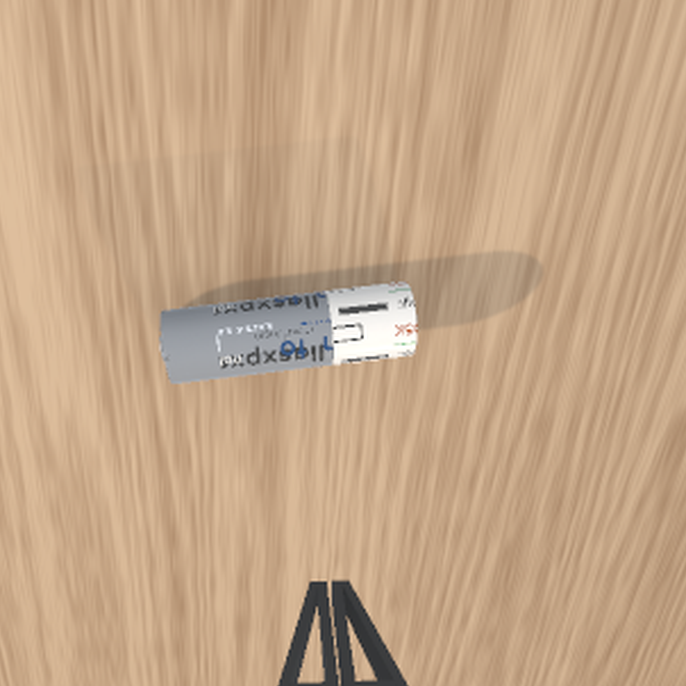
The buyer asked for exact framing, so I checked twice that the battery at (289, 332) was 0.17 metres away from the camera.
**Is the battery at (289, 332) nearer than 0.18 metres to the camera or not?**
Yes

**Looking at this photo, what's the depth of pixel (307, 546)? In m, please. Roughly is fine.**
0.21 metres

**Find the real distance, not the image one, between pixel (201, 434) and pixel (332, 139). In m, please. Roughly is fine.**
0.08 metres

